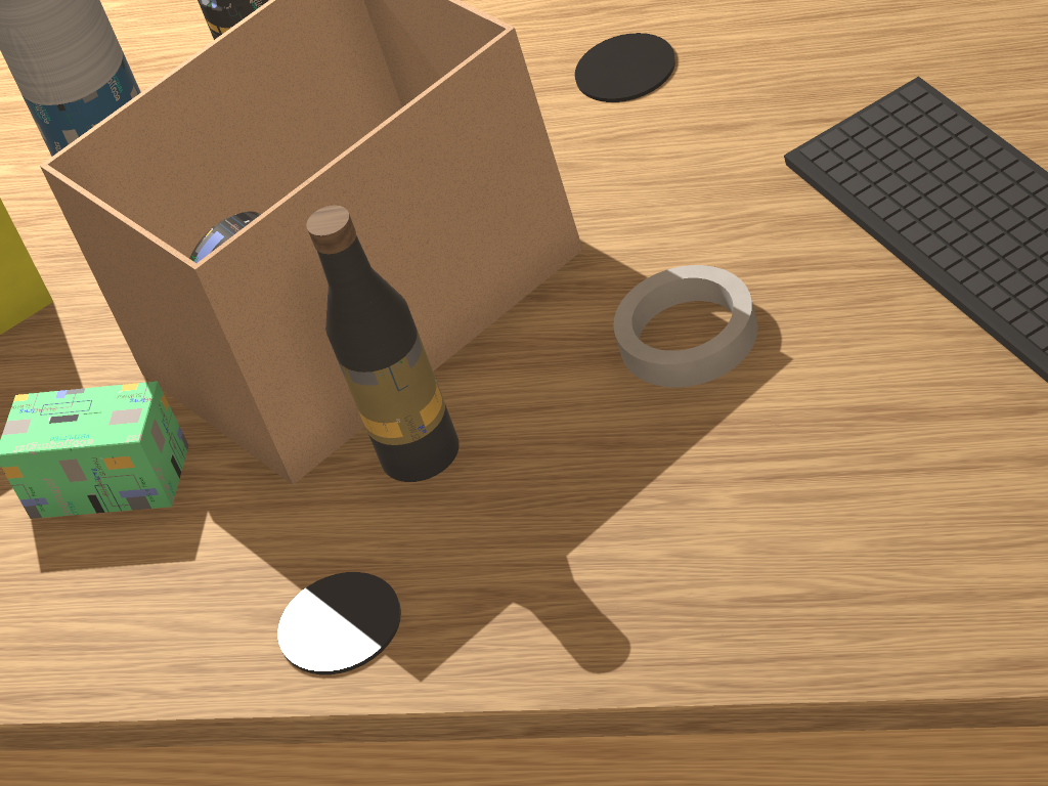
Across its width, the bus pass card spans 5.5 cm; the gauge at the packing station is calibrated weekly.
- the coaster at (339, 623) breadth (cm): 9
